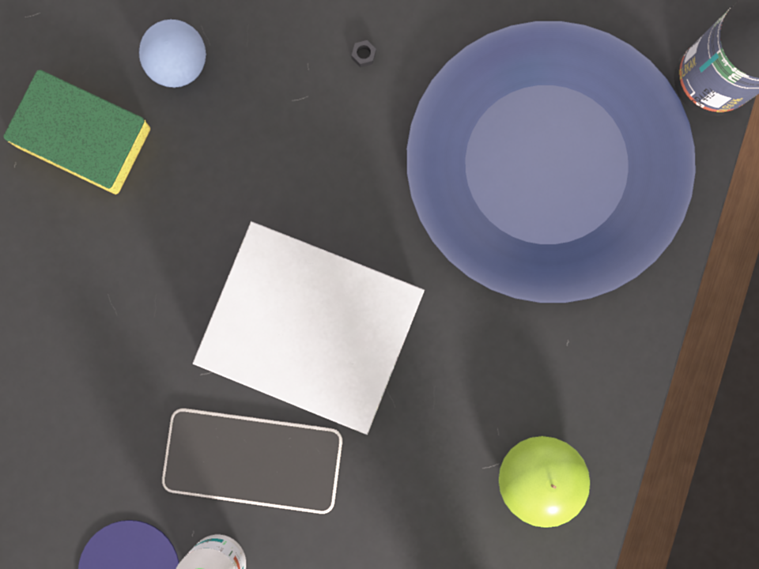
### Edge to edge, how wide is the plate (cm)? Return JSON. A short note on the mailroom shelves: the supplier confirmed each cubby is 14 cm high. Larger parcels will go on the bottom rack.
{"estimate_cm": 24.3}

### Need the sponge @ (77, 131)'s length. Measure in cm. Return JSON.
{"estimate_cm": 10.9}

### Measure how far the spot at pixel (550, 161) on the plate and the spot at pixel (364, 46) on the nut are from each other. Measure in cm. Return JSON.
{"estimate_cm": 19.2}

